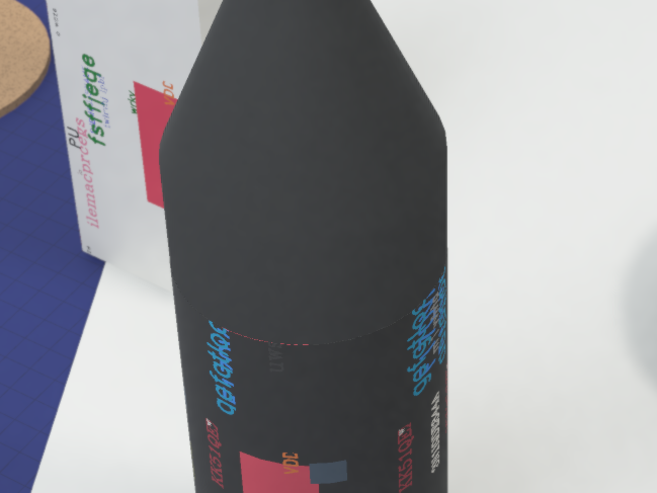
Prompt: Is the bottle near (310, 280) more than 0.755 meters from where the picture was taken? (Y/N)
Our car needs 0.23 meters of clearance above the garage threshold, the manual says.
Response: N

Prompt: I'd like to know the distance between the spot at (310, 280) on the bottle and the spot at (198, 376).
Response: In the real scene, the spot at (310, 280) on the bottle and the spot at (198, 376) are separated by 0.061 meters, point to point.

